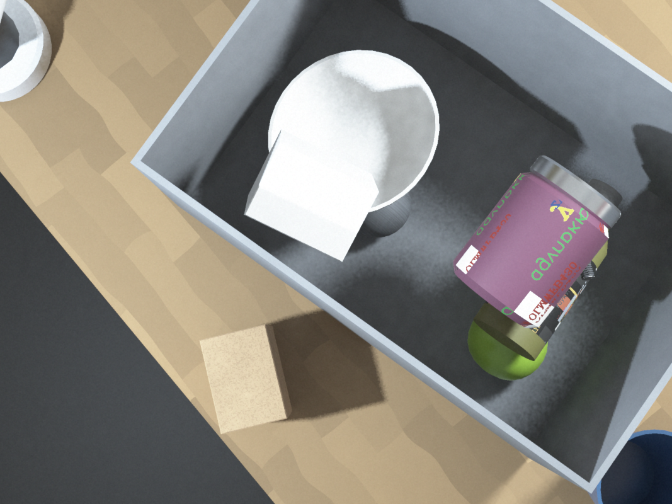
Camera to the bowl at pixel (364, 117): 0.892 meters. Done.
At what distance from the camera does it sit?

0.892 meters

